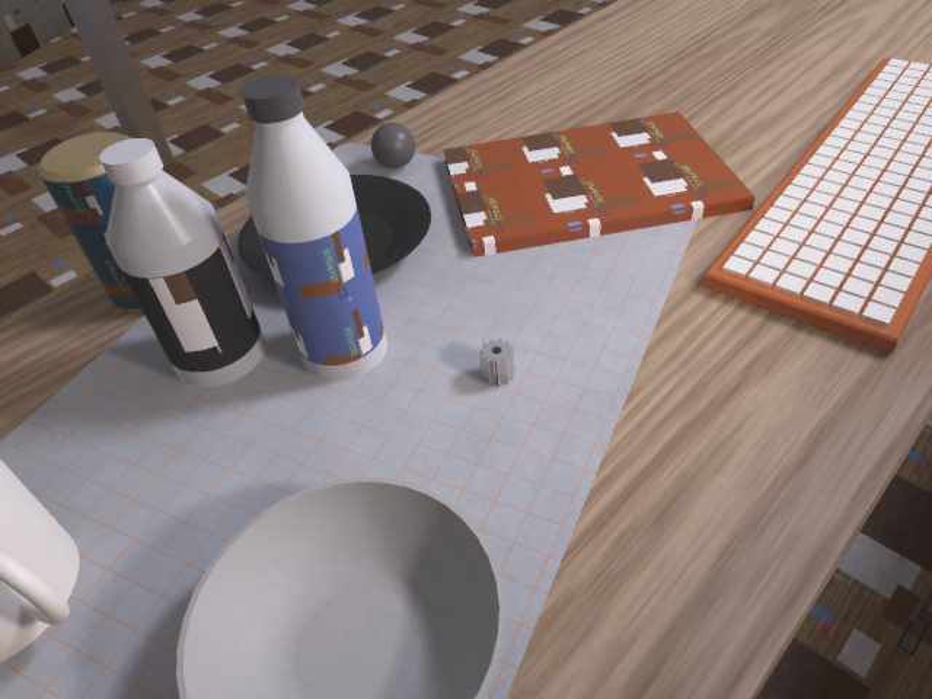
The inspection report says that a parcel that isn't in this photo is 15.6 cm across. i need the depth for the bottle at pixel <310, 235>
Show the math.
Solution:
Physical span ≈ 5.8 cm
Opposite edges: (262, 243), (357, 210)
Apparent span = √((357 - 262)² + (243 - 210)²) = 101 px
Focal length ≈ 690 px
Distance = focal length · physical span / apparent span = 690 · 5.8 / 101 = 39.6 cm
